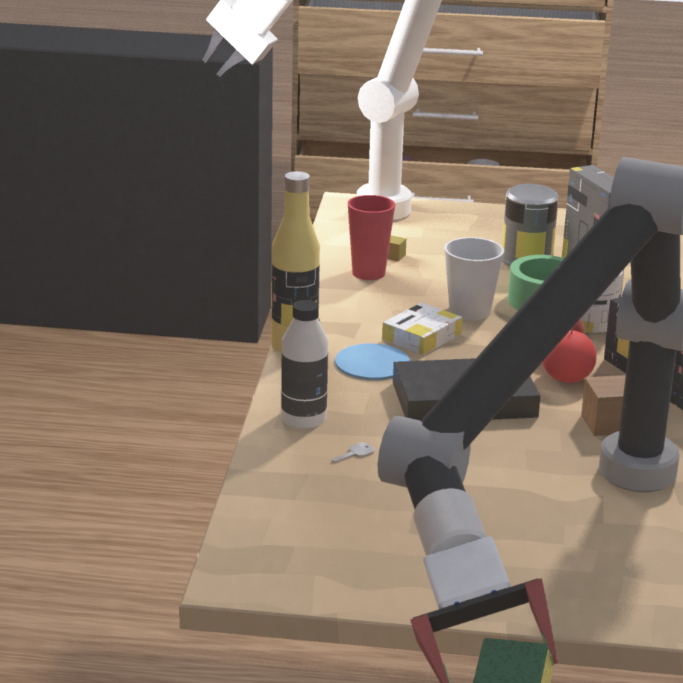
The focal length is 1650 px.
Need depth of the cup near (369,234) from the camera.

228 cm

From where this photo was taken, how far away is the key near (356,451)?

188 cm

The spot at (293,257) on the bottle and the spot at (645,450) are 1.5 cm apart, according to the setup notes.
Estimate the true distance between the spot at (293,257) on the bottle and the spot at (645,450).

It looks closer to 51 cm, so I'd double-check that 1.5 cm.

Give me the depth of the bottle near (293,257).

205 cm

